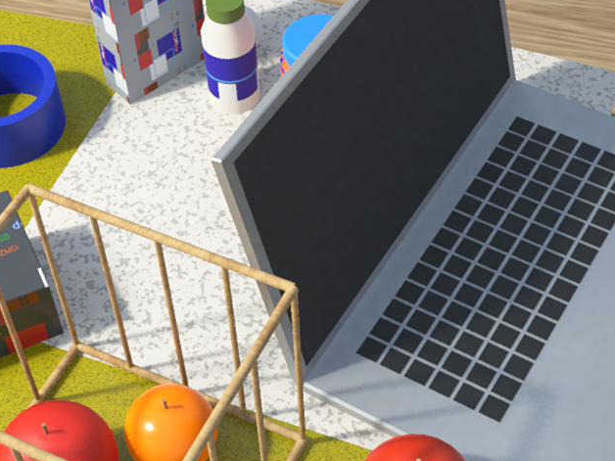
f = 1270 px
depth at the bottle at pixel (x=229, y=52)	39.4 inches
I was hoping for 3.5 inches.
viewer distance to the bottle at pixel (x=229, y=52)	39.4 inches
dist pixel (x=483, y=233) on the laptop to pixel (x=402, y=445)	9 inches
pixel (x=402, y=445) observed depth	30.8 inches
